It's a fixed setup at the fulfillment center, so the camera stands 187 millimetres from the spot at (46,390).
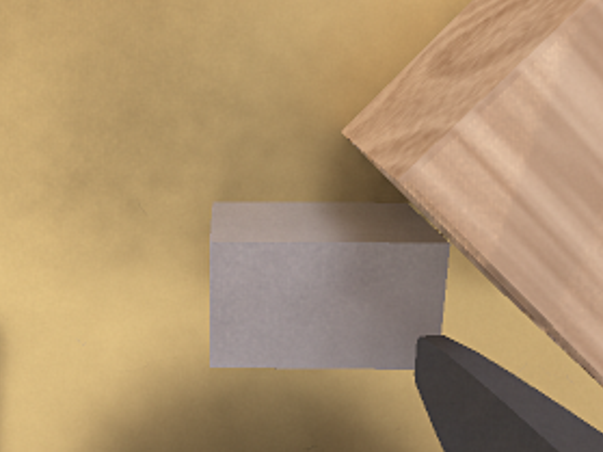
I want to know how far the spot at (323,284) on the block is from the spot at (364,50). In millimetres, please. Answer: 60
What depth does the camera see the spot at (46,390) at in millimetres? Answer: 187
